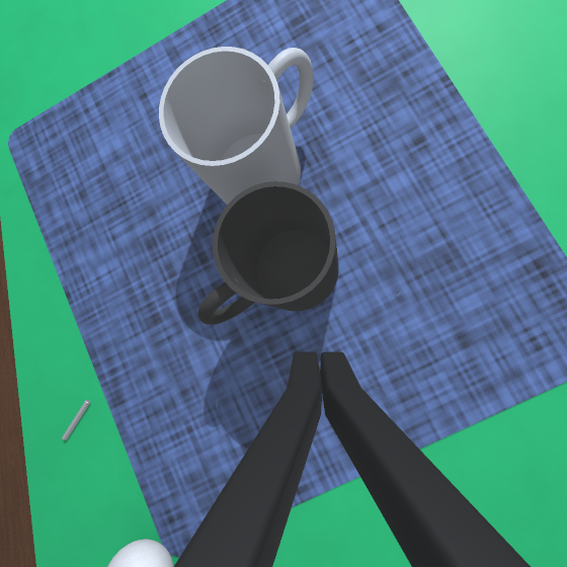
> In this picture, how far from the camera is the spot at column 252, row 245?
Approximately 0.287 m.
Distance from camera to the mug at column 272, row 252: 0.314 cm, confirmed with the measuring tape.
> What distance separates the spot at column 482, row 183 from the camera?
Approximately 0.297 m.
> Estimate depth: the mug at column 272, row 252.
Roughly 0.314 m. The 0.314 cm figure must have the wrong number or unit.
